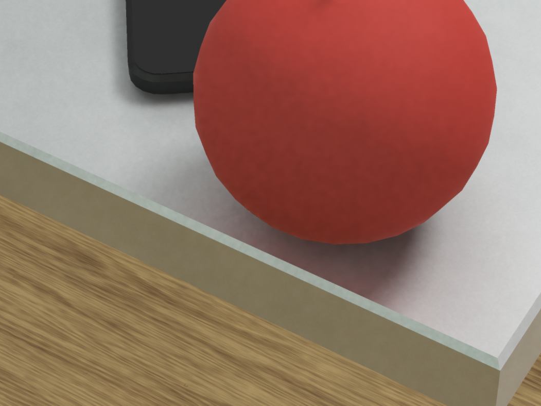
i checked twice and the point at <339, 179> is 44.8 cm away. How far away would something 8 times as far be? It works out to 358.4 cm.
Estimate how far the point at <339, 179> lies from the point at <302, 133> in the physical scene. Between the point at <302, 133> and the point at <339, 179>, the distance is 1.6 cm.
